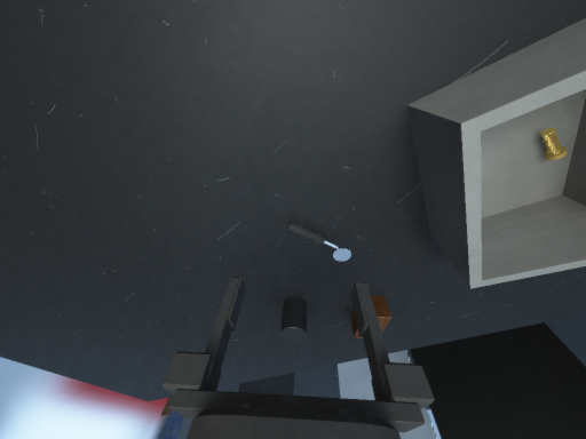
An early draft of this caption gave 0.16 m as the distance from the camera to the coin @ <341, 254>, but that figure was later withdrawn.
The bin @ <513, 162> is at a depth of 0.144 m.
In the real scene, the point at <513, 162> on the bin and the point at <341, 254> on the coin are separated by 0.147 m, point to point.
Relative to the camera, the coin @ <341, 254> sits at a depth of 0.21 m.
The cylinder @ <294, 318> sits 0.239 m from the camera.
